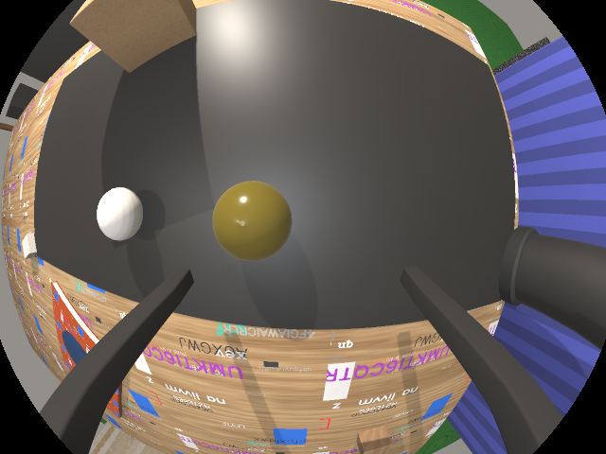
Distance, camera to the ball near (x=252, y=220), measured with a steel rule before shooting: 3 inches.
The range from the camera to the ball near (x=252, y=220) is 3 inches.
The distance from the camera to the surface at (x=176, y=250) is 4 inches.
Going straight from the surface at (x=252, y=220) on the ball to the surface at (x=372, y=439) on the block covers 10 inches.
